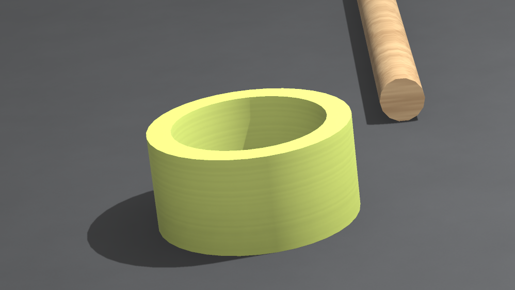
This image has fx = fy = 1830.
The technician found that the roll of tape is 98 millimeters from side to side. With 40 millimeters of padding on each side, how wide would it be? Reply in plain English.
That would be 178 millimeters.
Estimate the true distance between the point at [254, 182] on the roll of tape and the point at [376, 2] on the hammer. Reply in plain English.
Straight line: 324 millimeters.
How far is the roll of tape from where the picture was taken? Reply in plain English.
843 millimeters from the camera.
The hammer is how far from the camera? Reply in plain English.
1145 millimeters from the camera.
